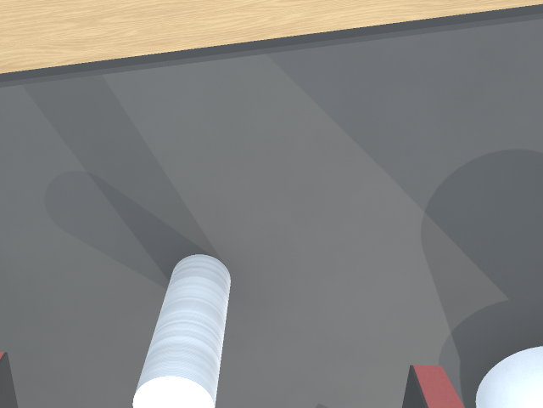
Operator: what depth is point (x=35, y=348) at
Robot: Somewhere near 304mm.
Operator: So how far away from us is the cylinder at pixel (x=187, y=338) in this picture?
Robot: 218mm, roughly.
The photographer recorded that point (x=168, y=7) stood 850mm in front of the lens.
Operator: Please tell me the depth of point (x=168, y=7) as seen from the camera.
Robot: Using the given value, 850mm.
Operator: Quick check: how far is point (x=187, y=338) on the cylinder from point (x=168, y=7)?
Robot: It comes to 738mm.
